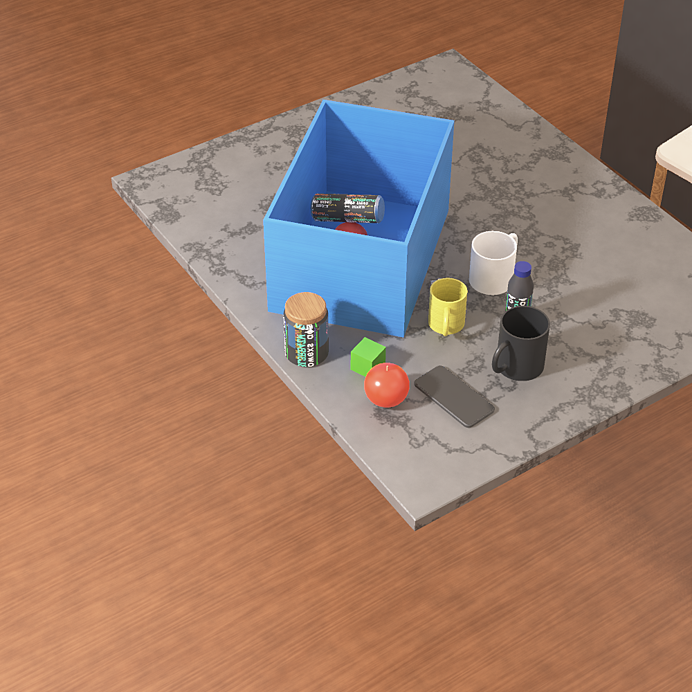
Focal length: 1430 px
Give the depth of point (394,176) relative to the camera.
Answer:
2.84 m
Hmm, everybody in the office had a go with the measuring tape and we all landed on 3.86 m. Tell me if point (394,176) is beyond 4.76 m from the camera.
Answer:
no
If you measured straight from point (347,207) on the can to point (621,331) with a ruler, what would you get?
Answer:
0.76 m
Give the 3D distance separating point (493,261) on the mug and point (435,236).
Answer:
0.23 m
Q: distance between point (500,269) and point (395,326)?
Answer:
0.31 m
